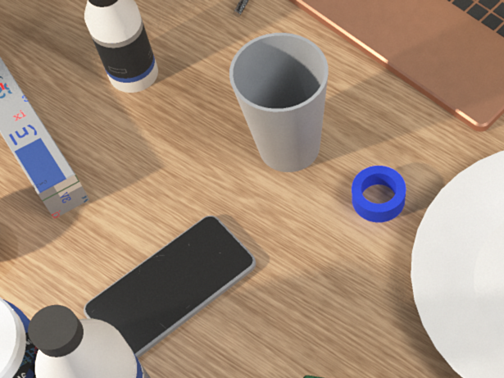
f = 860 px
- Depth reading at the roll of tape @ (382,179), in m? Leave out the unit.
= 0.79
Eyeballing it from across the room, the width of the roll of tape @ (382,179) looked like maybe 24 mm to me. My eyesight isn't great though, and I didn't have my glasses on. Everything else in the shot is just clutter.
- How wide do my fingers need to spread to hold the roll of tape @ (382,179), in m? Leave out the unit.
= 0.048
